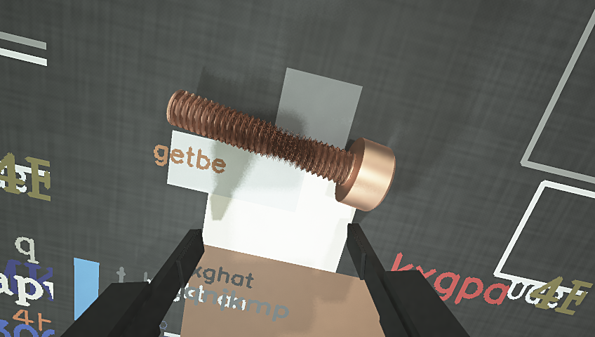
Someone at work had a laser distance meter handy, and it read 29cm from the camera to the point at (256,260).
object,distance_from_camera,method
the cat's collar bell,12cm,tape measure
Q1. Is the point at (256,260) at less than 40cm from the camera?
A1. yes

